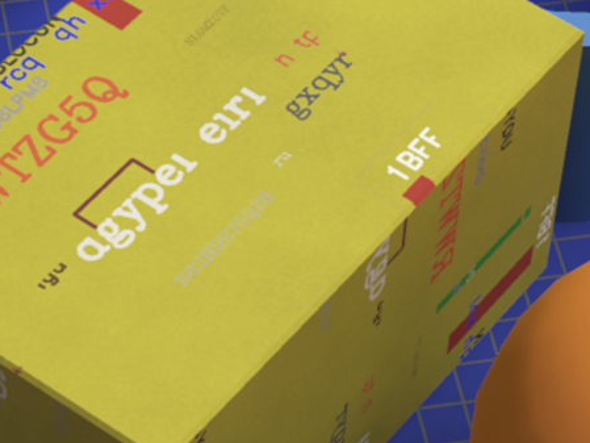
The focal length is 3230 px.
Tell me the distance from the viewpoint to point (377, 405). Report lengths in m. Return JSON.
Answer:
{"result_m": 0.549}
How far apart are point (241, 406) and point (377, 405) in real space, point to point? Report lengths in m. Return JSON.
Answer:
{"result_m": 0.059}
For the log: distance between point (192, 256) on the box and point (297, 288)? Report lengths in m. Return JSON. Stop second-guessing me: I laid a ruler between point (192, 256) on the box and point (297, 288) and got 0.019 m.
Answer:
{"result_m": 0.019}
